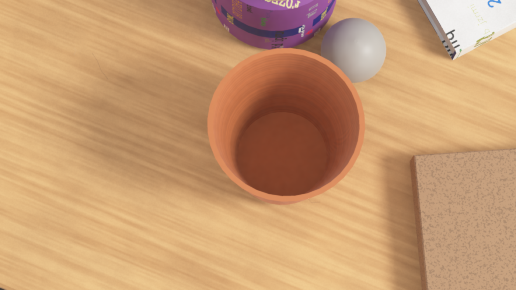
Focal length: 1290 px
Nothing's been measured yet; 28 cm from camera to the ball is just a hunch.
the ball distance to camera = 76.9 cm
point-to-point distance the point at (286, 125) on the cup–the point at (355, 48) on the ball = 6.6 cm
